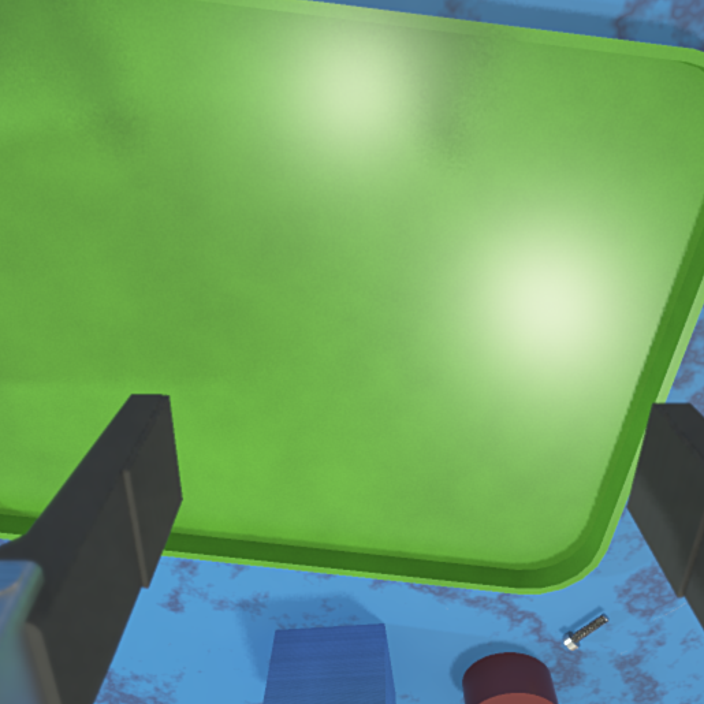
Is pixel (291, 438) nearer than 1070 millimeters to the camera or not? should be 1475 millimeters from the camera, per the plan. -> Yes.
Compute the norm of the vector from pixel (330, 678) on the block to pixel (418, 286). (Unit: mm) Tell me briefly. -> Straight-line distance, pixel (330, 678) on the block to pixel (418, 286): 178 millimeters.
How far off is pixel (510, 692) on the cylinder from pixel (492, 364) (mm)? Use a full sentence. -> The straight-line distance between pixel (510, 692) on the cylinder and pixel (492, 364) is 160 millimeters.
